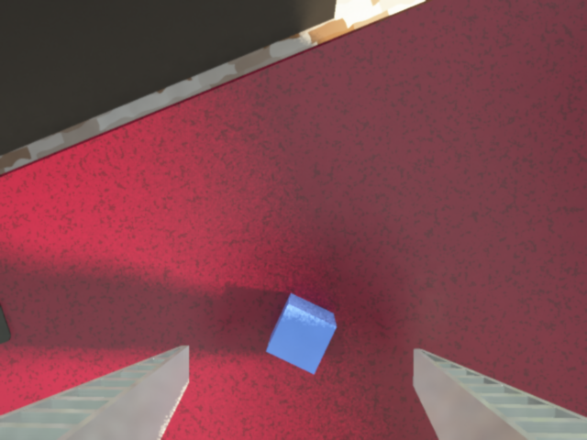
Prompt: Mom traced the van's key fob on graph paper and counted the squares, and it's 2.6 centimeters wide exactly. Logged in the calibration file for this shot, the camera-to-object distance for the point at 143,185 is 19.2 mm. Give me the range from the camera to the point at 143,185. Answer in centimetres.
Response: Roughly 19.2 centimeters. The 19.2 mm figure must have the wrong number or unit.

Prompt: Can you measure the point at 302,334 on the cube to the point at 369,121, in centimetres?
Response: 9.9 centimeters

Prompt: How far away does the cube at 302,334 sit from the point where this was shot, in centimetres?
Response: 16.8 centimeters

